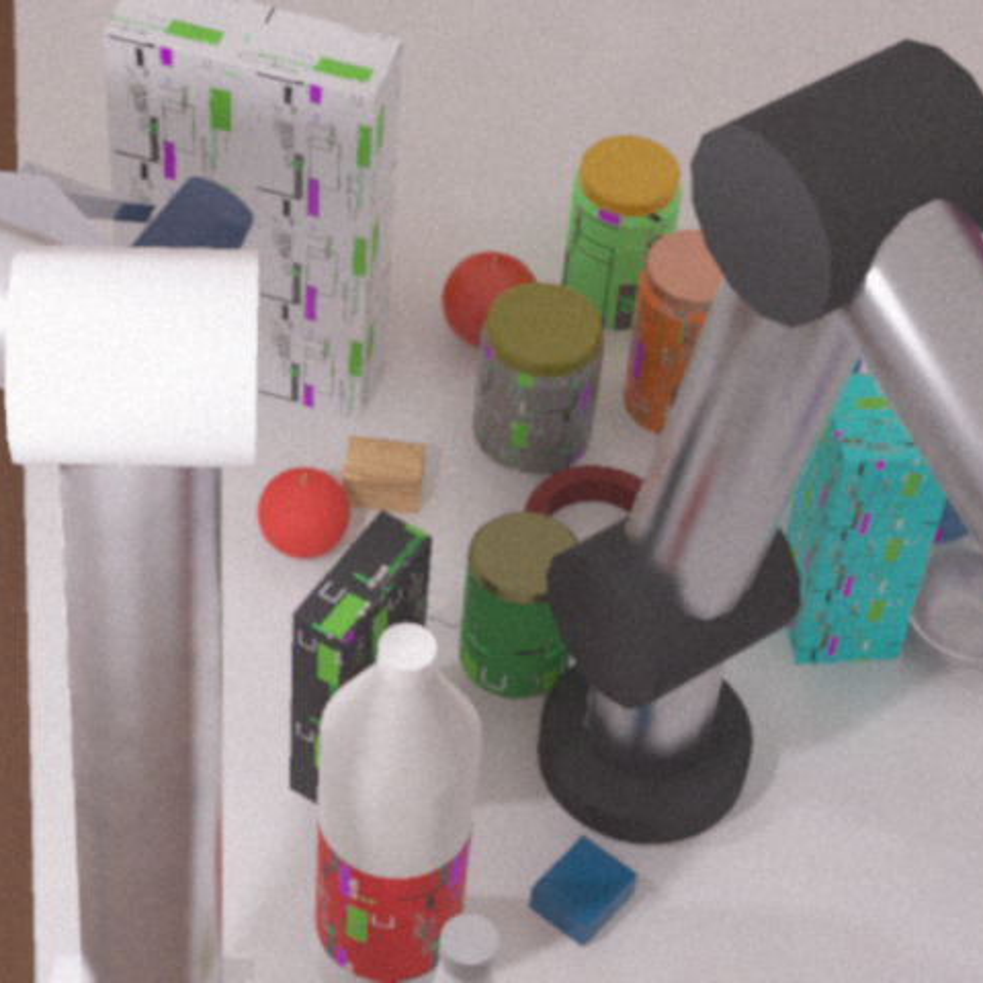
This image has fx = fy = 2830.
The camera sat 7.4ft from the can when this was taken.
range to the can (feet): 7.4
